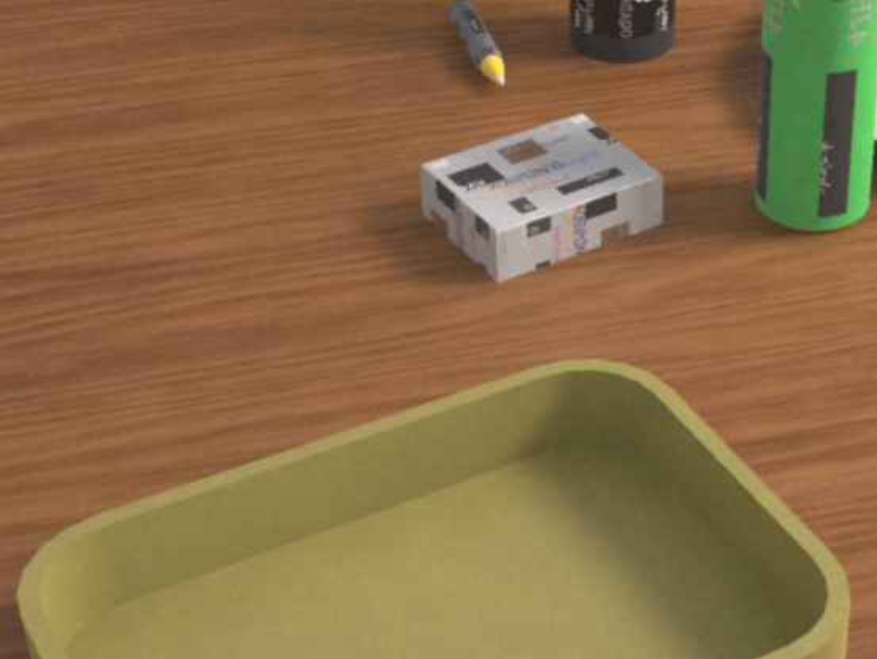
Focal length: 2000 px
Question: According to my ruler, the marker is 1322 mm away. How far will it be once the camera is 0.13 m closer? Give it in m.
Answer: 1.192 m

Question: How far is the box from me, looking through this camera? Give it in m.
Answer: 1.13 m

